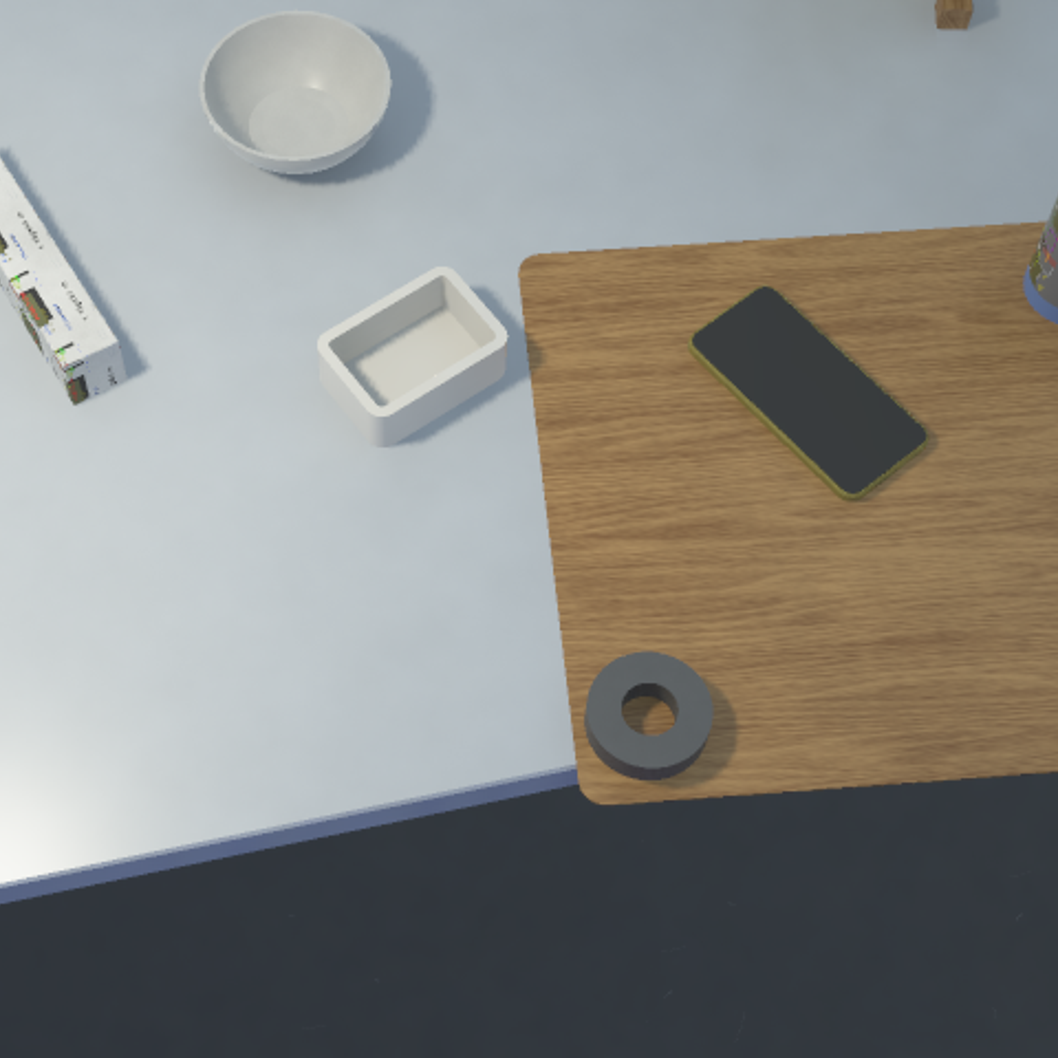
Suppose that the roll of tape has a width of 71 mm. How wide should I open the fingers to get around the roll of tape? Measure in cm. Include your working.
Actual size = 7.1 cm (given)
So the width is 7.1 cm.
